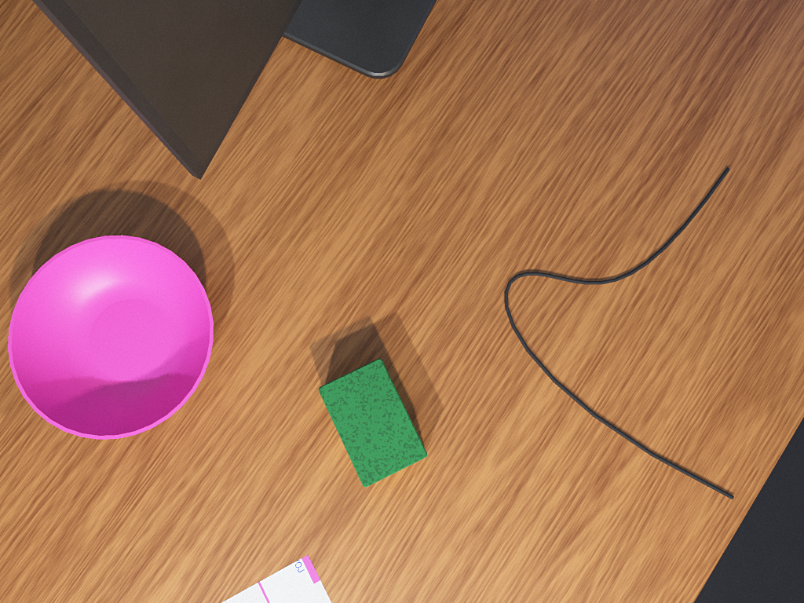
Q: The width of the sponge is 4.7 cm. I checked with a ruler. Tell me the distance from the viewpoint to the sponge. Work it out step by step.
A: Actual size = 4.7 cm (your figure)
Edge pixels: (341, 437), (405, 407)
Size in pixels = √((405 − 341)² + (437 − 407)²) = 71 px
Focal length ≈ 670 px
Depth = focal length × actual size ÷ size in pixels = 670 × 4.7 ÷ 71 = 44.4 cm
